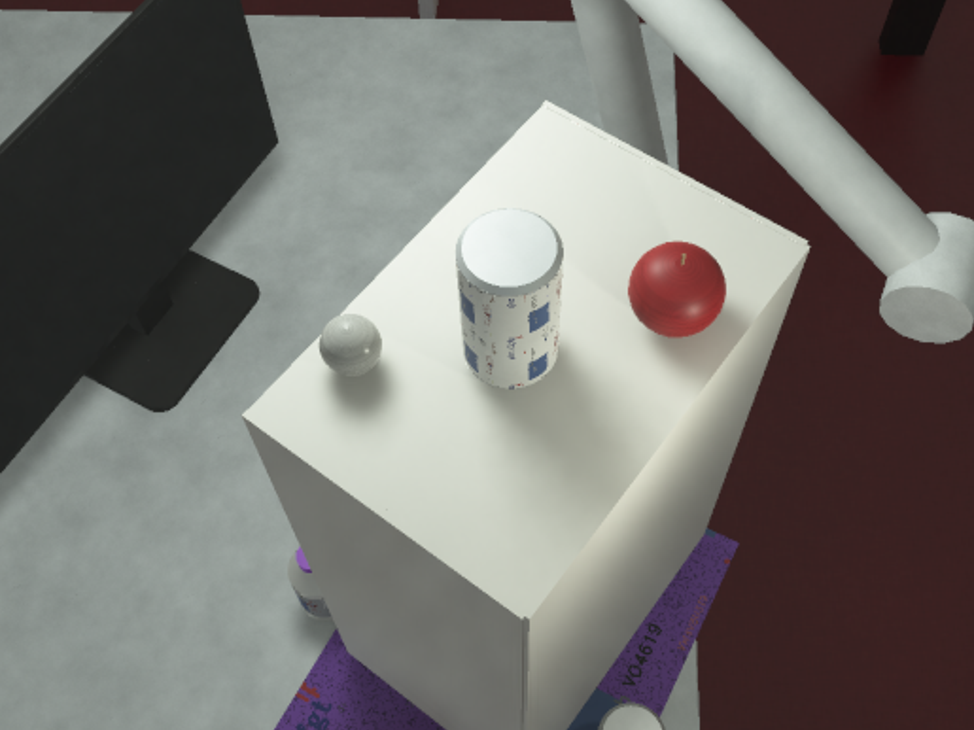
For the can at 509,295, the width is 62mm.
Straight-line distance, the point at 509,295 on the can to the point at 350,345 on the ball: 133mm.
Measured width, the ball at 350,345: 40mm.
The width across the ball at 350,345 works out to 40mm.
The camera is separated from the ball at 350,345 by 753mm.
